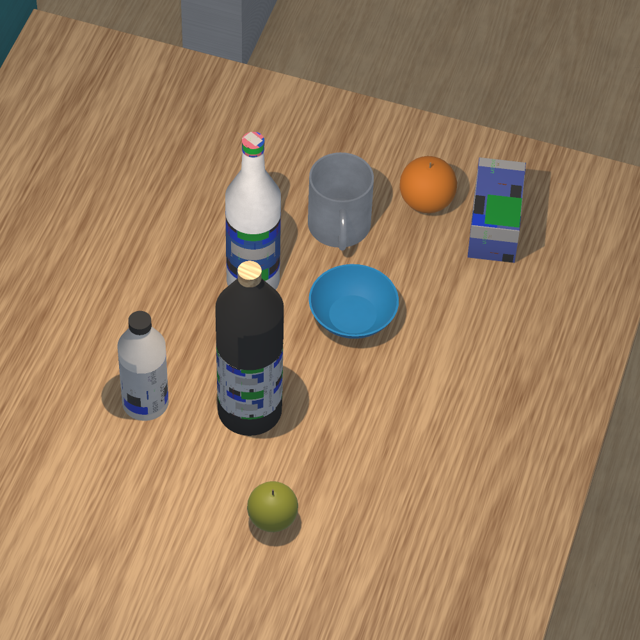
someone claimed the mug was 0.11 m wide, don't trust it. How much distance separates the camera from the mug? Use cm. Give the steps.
Real size ≈ 9.0 cm
Edge pixels: (309, 200), (372, 202)
Size in pixels = √((372 - 309)² + (202 - 200)²) = 63 px
Focal length ≈ 2210 px
Depth = focal length × real size / size in pixels = 2210 × 9.0 / 63 = 315.7 cm
